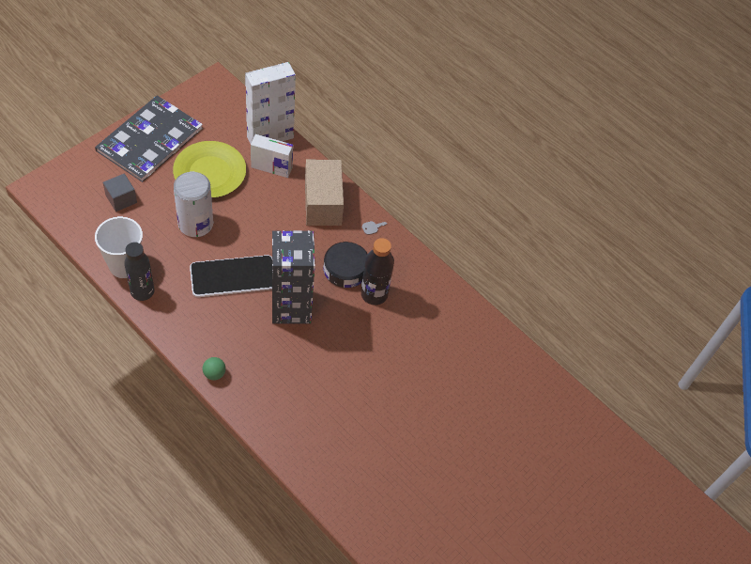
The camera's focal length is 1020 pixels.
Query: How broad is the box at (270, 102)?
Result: about 0.1 metres
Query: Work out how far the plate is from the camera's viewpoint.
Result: about 2.02 metres
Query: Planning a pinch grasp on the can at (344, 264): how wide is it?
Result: about 0.07 metres
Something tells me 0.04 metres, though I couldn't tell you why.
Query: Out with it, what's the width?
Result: about 0.07 metres
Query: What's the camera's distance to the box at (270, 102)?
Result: about 1.96 metres
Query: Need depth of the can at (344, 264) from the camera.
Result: about 1.88 metres
